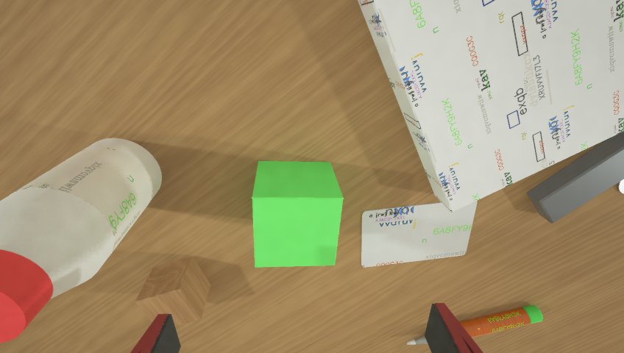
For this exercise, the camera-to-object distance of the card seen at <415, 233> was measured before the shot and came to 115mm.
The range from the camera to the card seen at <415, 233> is 115mm.
